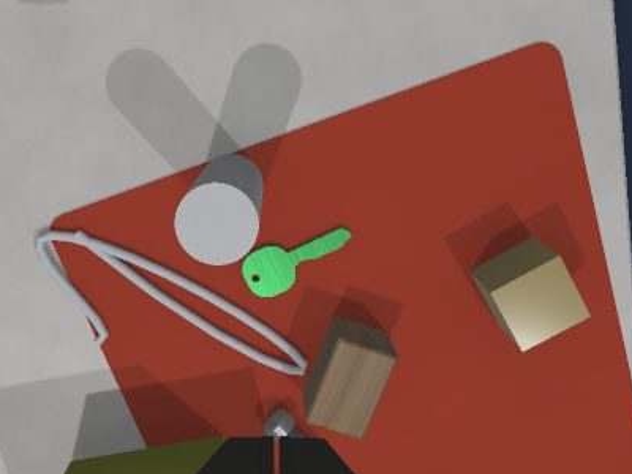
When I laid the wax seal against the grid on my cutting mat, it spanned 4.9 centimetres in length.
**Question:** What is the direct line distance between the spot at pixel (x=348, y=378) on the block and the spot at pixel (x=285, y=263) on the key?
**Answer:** 6.2 centimetres

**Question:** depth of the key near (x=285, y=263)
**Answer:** 32.2 centimetres

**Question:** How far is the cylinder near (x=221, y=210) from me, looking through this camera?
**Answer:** 23.4 centimetres

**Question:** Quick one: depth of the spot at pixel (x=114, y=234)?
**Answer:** 31.7 centimetres

